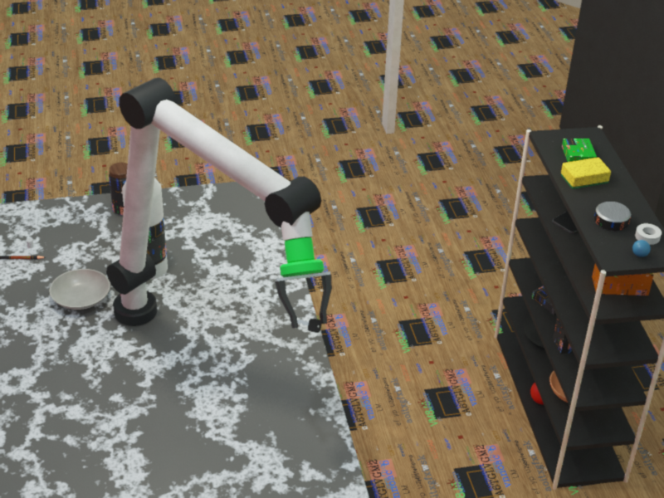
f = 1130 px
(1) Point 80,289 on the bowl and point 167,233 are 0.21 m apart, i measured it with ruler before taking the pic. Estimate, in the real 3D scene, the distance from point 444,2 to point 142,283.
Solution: Approximately 2.48 m.
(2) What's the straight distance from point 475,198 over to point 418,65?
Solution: Approximately 0.74 m.
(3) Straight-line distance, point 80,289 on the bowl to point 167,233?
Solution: 0.21 m.
